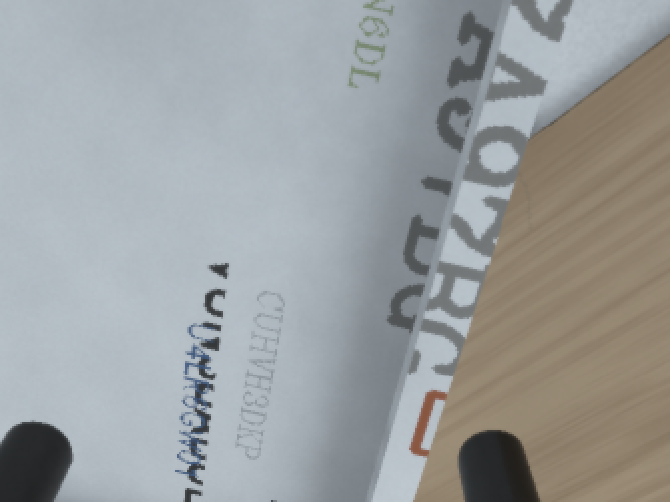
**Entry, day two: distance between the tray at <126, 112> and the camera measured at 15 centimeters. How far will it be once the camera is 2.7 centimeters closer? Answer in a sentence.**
It works out to 12.3 centimeters.

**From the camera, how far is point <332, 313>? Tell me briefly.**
17 centimeters.

